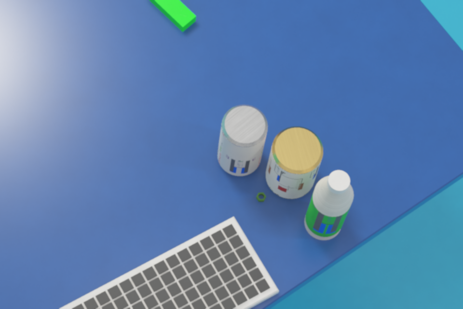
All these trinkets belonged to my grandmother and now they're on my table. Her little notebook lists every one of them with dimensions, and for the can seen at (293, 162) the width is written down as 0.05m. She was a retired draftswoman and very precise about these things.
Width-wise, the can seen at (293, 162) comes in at 0.05m.
